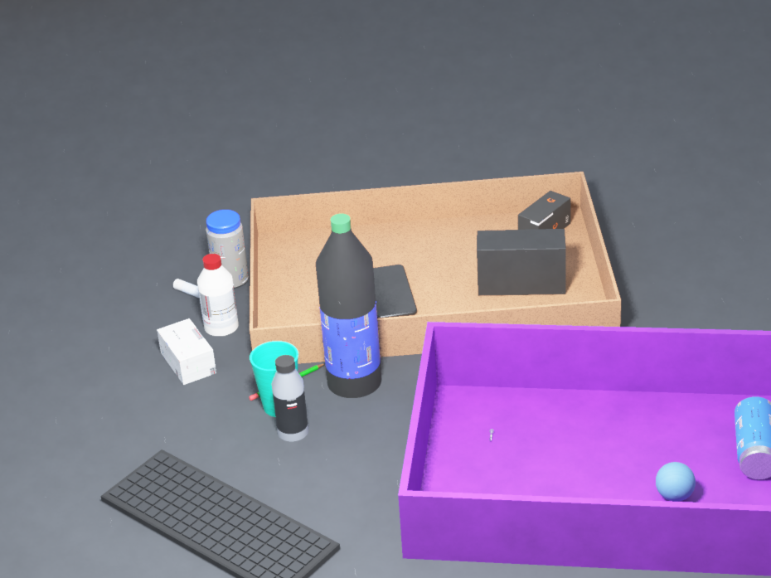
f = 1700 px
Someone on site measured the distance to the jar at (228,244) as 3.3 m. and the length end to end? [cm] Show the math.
Depth = 330.0 cm (as stated)
Opposite edges: (221, 210), (230, 274)
Size in pixels = √((230 − 221)² + (274 − 210)²) = 65 px
Real size = depth × size in pixels / focal length = 330.0 × 65 / 1700 = 12.6 cm
